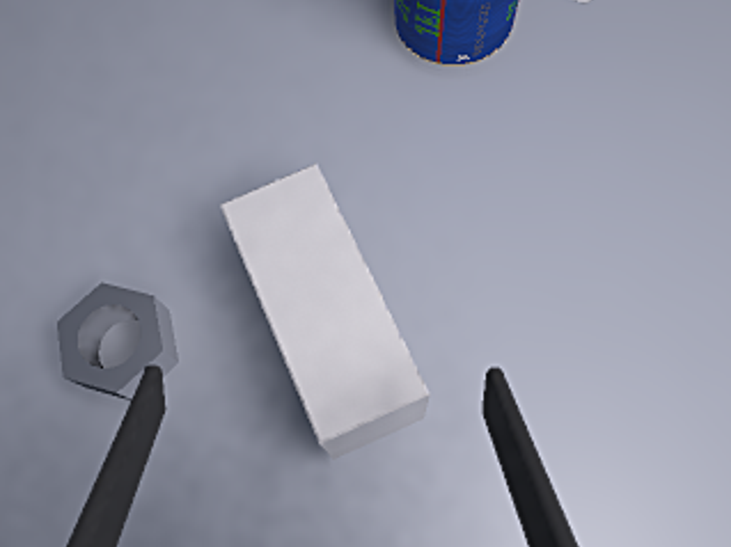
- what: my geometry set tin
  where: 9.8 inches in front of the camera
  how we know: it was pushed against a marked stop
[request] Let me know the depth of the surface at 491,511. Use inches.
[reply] 9.9 inches
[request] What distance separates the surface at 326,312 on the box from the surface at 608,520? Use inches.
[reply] 4.9 inches
